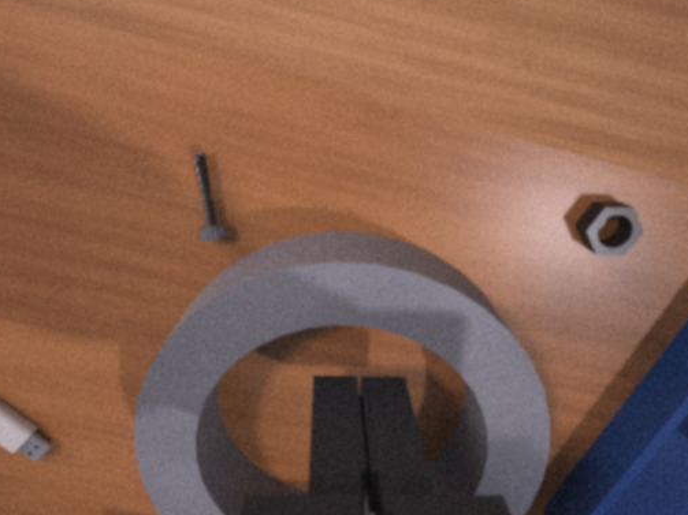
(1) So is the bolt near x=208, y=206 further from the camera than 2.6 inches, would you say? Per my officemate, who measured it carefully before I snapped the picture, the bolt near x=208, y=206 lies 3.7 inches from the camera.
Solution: yes
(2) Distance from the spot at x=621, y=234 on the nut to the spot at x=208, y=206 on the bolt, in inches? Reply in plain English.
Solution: The spot at x=208, y=206 on the bolt and the spot at x=621, y=234 on the nut are 3.3 inches apart.
